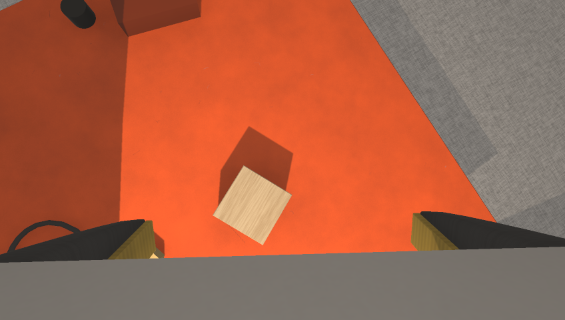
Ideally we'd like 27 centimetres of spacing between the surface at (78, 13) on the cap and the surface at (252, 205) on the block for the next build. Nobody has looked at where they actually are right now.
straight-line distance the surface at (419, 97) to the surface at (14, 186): 122 centimetres
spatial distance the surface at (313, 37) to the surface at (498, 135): 117.8 centimetres
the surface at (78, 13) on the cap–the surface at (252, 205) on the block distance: 26.5 centimetres
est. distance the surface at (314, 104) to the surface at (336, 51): 7.1 centimetres
